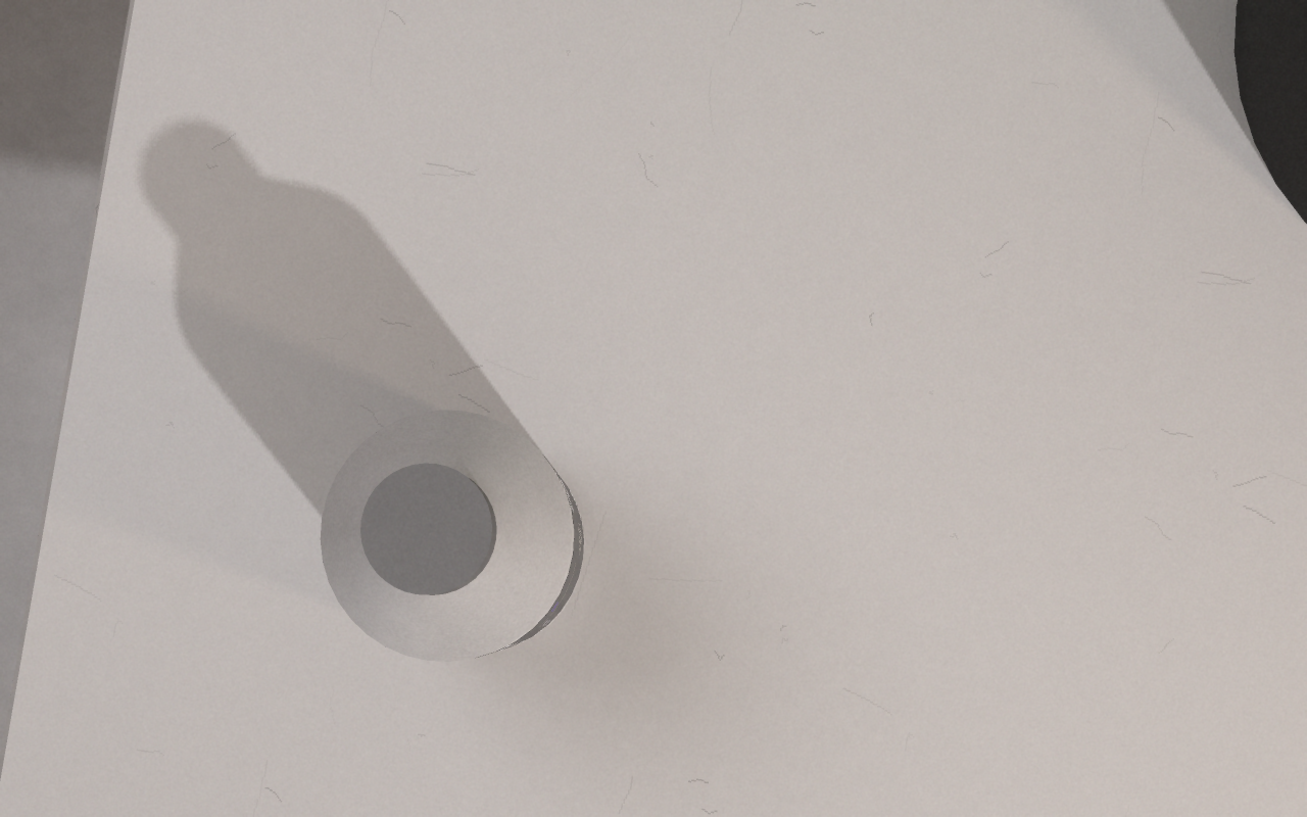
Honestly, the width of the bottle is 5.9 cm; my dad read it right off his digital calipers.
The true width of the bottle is 5.9 cm.
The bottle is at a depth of 42.2 cm.
